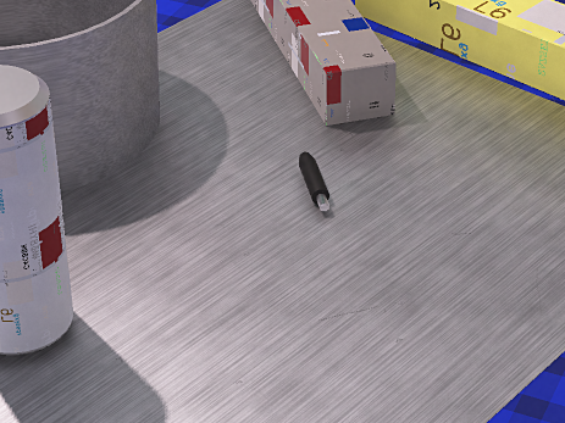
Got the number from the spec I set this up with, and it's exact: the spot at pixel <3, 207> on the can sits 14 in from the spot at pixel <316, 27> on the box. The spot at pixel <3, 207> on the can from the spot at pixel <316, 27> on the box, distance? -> 14 in
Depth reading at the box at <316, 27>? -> 42.7 in
